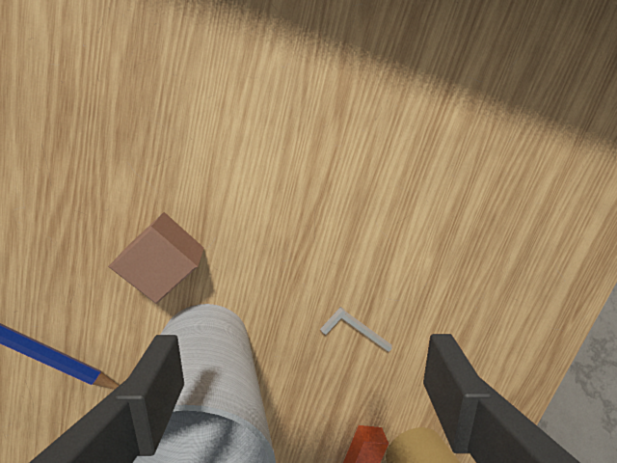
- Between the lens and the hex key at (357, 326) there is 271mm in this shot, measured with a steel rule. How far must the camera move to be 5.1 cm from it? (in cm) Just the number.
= 22
